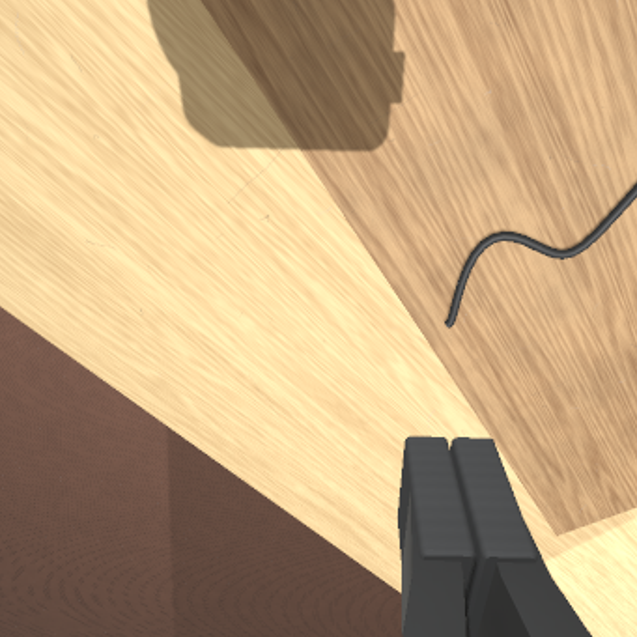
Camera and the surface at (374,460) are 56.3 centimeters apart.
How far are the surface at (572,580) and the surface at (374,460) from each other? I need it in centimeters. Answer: 34.8 centimeters
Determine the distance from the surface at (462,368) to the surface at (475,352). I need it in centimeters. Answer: 2.3 centimeters
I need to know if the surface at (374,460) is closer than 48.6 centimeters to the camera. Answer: No
